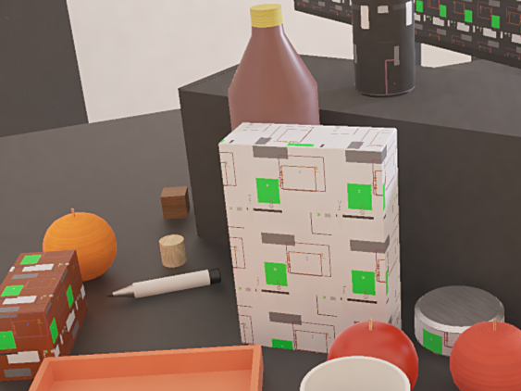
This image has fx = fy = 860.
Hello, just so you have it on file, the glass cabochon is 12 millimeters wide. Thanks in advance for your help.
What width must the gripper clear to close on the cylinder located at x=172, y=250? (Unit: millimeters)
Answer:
27 mm
